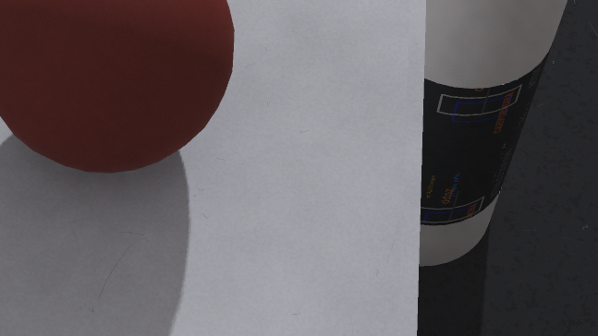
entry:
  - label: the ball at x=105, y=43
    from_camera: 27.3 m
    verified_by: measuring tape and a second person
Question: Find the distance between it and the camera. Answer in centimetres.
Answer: 27.3 m can't be right. It looks like about 27.3 cm.

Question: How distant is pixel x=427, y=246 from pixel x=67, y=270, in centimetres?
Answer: 38.3 cm

